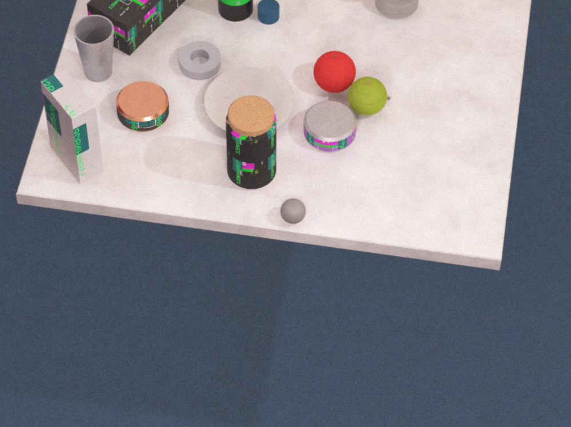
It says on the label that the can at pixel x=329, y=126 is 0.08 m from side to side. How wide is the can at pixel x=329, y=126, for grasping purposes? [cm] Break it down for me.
True span = 8.0 cm (your figure)
No estimate is needed, so the answer is 8.0 cm.
